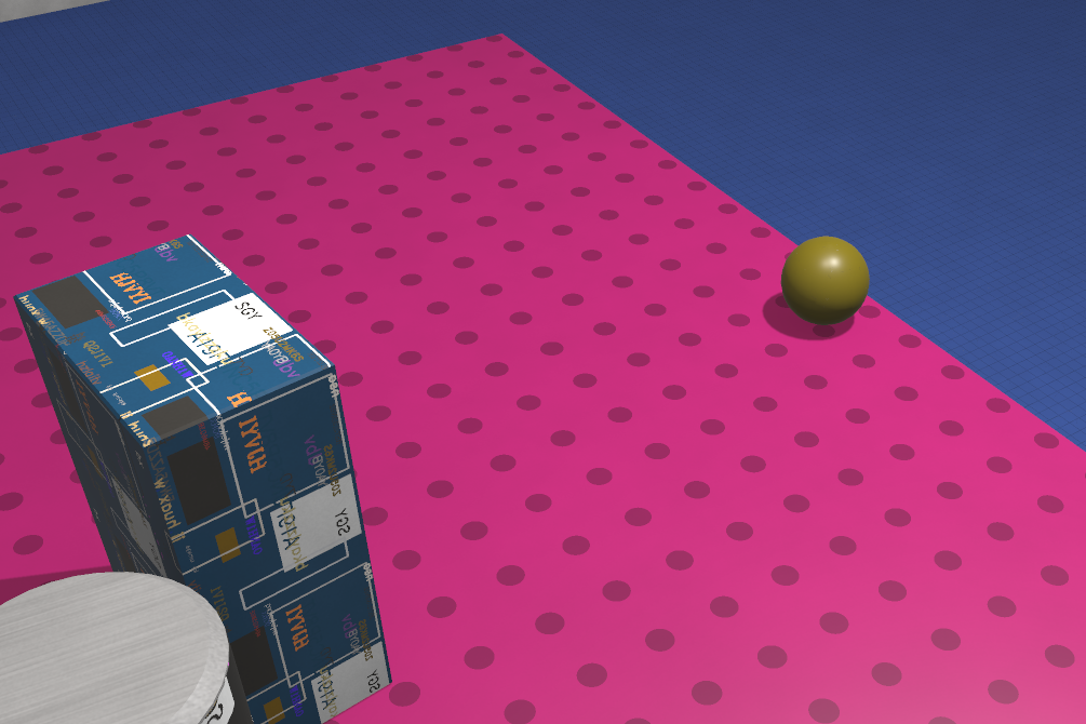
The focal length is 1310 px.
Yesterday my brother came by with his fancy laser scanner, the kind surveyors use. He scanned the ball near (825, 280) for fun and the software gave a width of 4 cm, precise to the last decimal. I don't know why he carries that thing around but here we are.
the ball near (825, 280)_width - 4 cm
